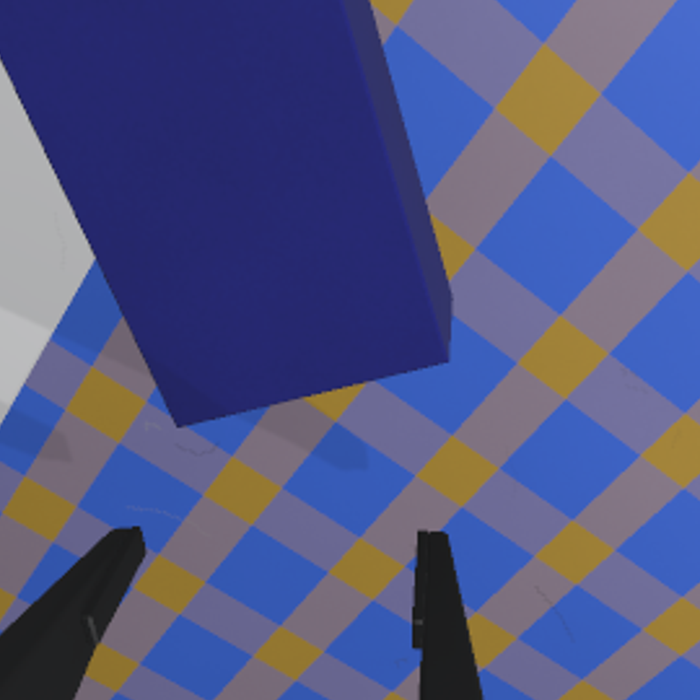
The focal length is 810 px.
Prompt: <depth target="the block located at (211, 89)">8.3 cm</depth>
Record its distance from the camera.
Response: 8.3 cm, going by the figure you gave.

